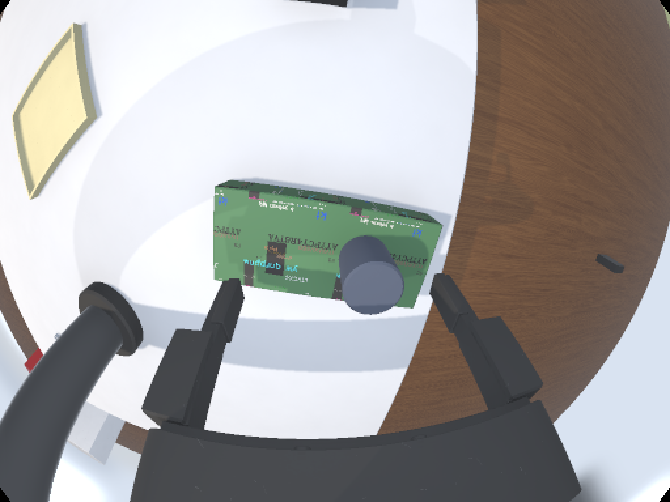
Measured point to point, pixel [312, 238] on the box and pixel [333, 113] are 8.1 cm apart.
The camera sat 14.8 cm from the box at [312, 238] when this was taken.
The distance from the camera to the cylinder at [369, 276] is 11.8 cm.
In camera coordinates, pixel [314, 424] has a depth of 28 cm.
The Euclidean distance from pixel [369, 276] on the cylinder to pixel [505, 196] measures 120.6 cm.
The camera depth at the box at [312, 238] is 14.8 cm.
